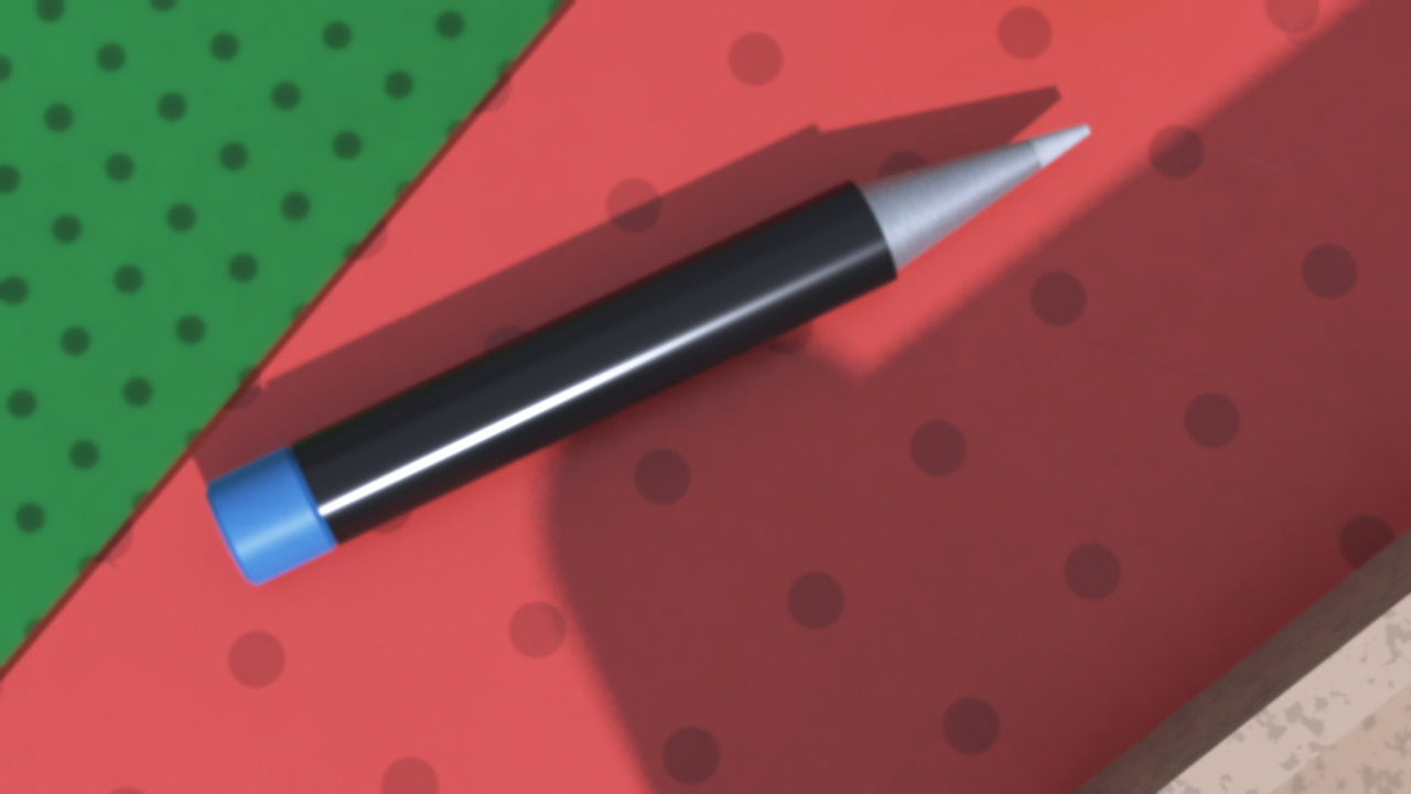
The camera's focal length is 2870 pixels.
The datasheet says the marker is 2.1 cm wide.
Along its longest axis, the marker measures 18.2 cm.
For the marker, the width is 2.1 cm.
